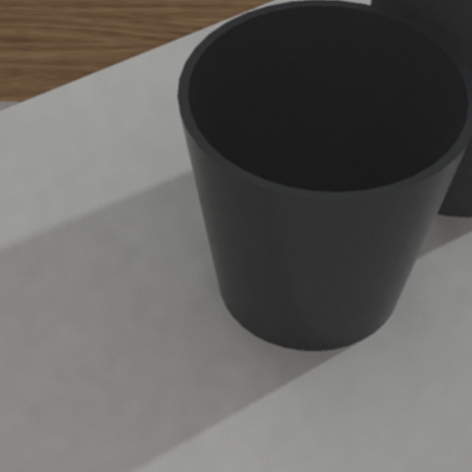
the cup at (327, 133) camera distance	43.6 centimetres
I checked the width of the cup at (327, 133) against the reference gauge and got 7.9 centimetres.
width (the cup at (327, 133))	7.9 centimetres
